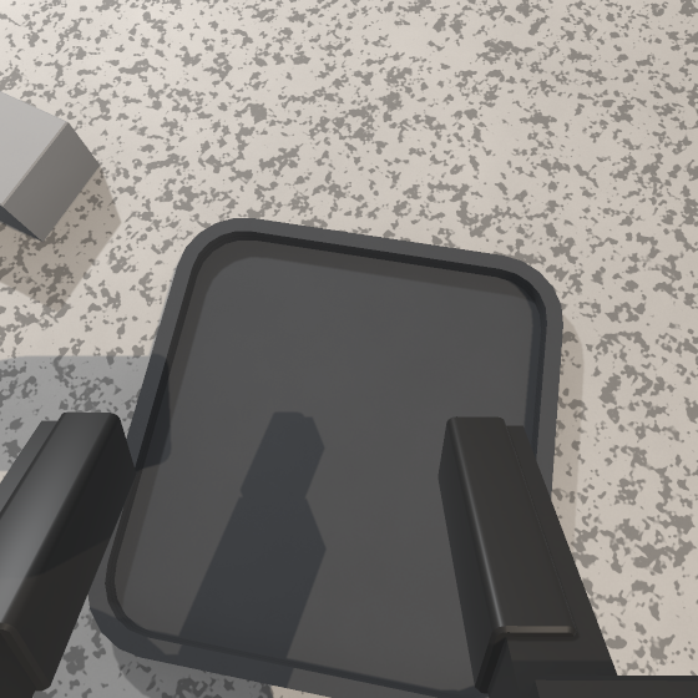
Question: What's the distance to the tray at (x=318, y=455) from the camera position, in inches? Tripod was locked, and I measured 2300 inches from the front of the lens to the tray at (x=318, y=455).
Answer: Roughly 7.8 inches. The 2300 inches figure must have the wrong number or unit.

